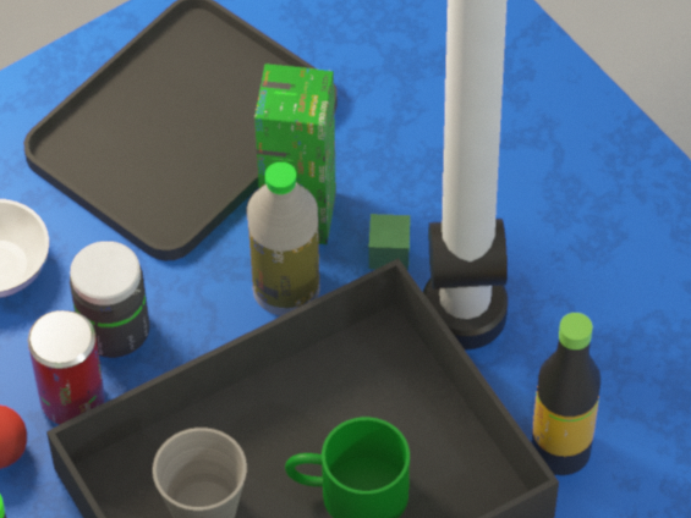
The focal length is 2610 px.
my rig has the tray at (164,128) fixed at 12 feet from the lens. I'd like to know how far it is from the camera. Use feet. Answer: 12 feet
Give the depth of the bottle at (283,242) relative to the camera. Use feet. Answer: 11 feet
